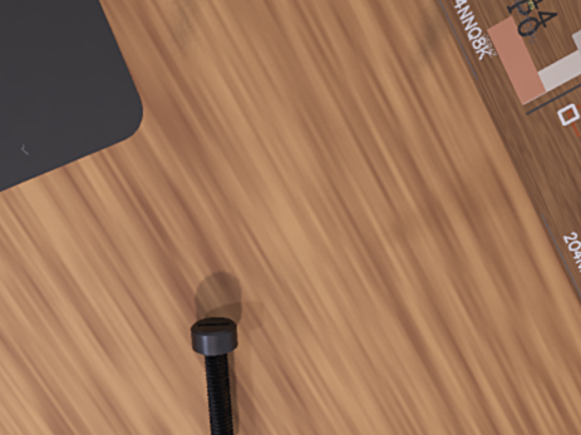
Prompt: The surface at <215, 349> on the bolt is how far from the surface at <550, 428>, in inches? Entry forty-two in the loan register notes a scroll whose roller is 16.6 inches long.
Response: About 5.8 inches

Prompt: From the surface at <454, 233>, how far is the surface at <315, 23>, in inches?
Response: About 3.8 inches

